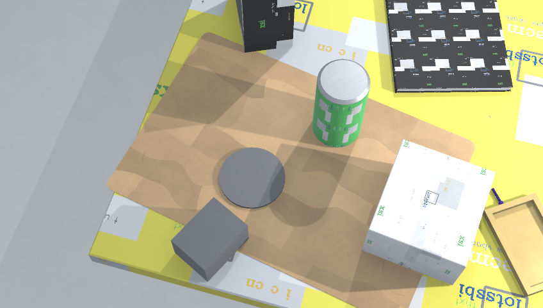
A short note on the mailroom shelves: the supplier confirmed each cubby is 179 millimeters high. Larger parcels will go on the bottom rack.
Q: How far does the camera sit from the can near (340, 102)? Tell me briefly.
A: Estimated at 916 millimeters.
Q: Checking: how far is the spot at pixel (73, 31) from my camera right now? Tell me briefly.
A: 2259 millimeters or so.
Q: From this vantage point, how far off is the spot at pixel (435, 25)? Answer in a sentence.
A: I'd estimate 1101 millimeters.
